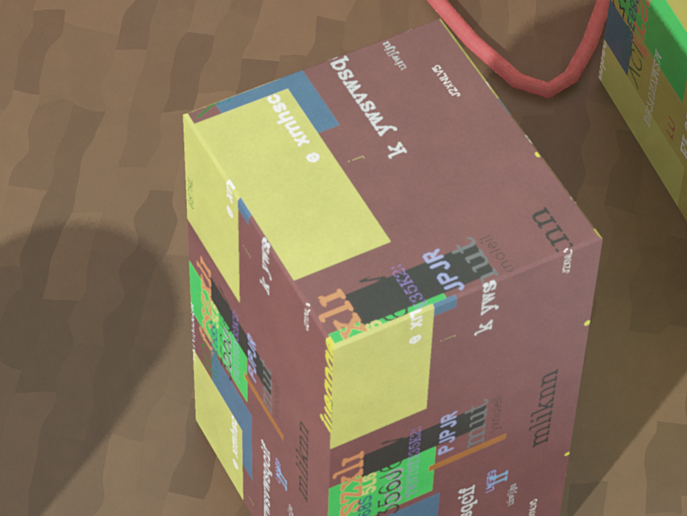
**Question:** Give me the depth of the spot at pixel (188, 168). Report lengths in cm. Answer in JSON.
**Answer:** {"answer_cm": 64.7}

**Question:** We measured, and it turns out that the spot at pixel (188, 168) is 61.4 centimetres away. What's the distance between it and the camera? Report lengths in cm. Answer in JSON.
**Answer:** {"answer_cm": 61.4}

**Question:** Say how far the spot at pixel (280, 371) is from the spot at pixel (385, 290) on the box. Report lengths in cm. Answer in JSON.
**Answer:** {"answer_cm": 4.6}

